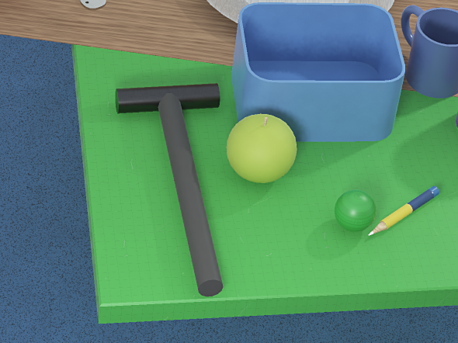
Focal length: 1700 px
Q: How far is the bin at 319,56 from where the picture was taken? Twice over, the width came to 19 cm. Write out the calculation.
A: Real size = 19.0 cm, as given
Opposite edges: (232, 72), (404, 72)
Size in the image = 404 - 232 = 172 px
Distance from the camera = focal length * real size / size in the image = 1700 * 19.0 / 172 = 187.8 cm
